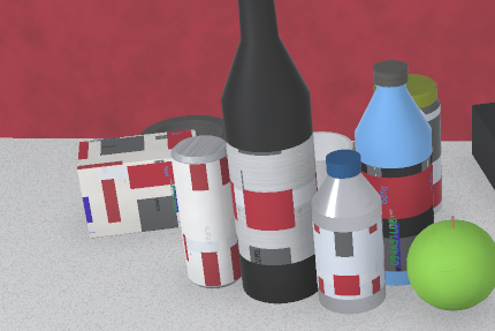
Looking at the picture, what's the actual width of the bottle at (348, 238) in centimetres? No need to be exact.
6 centimetres

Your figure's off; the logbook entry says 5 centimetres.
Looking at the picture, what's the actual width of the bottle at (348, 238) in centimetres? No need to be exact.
5 centimetres

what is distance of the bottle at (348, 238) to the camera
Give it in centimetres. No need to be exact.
89 centimetres

